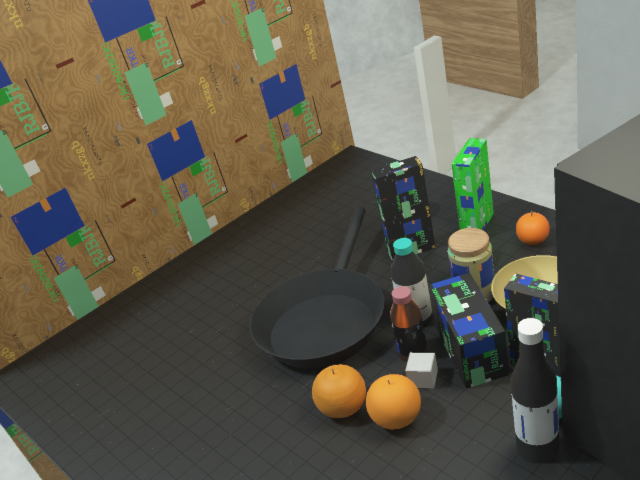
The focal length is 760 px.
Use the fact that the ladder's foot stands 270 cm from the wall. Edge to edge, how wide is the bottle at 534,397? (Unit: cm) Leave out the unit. 5.6
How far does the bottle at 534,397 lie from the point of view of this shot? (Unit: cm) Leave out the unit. 96.7
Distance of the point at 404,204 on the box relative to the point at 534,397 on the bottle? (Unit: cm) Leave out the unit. 55.2
